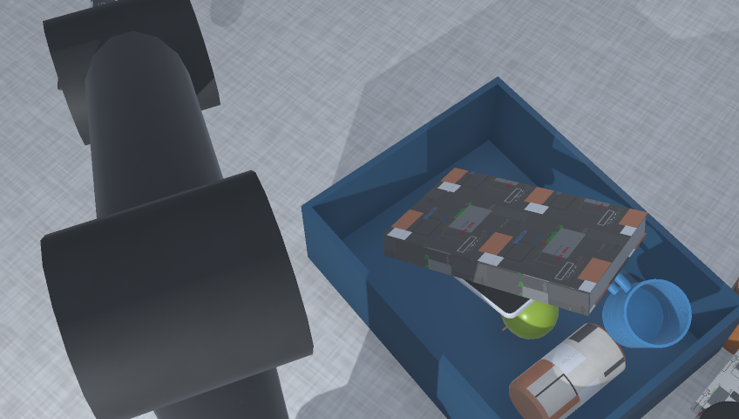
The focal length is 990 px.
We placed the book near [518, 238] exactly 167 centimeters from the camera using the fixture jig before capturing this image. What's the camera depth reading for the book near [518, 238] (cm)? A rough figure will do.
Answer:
167 centimeters
